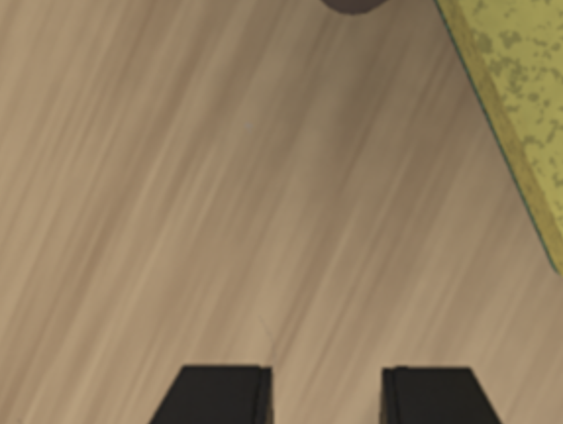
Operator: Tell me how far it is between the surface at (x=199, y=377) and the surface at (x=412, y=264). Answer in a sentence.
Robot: Measured in 3D, the distance from the surface at (x=199, y=377) to the surface at (x=412, y=264) is 0.107 meters.
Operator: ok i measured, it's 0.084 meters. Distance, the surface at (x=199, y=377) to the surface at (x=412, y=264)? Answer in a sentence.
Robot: The distance from the surface at (x=199, y=377) to the surface at (x=412, y=264) is 0.084 meters.
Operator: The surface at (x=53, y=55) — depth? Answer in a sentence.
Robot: The surface at (x=53, y=55) is at a depth of 0.158 meters.
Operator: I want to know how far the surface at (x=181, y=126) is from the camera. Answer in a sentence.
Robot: The surface at (x=181, y=126) has a depth from the camera of 0.153 meters.
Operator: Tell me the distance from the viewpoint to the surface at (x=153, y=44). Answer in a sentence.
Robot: The surface at (x=153, y=44) sits 0.154 meters from the camera.
